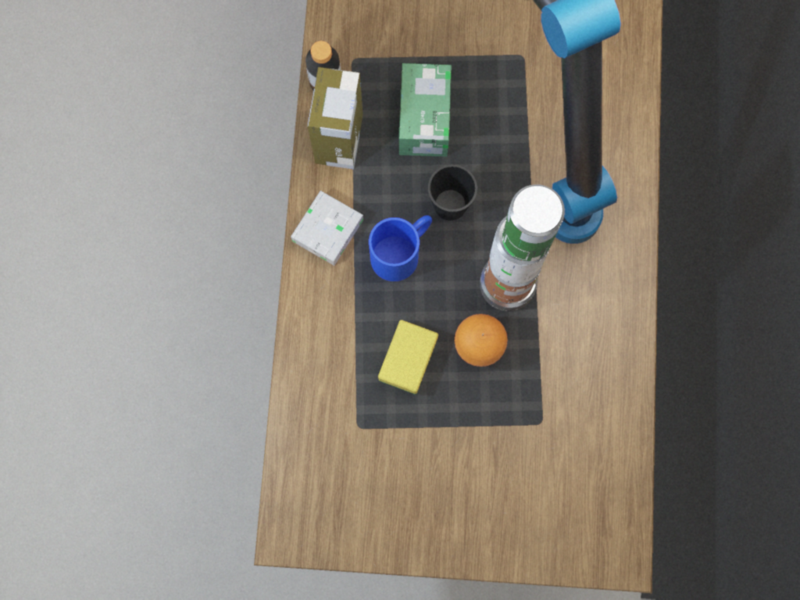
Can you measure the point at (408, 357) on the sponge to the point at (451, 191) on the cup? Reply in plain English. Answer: The distance is about 0.28 m.
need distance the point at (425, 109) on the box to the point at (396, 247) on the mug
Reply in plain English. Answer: I'd say 0.21 m.
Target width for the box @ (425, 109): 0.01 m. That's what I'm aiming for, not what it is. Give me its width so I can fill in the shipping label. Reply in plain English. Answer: I'd put it at 0.07 m.
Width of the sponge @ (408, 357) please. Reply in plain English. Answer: I'd estimate 0.06 m.
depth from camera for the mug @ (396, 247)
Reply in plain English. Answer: It's roughly 1.8 m from the lens.
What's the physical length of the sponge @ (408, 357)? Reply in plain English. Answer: 0.1 m.
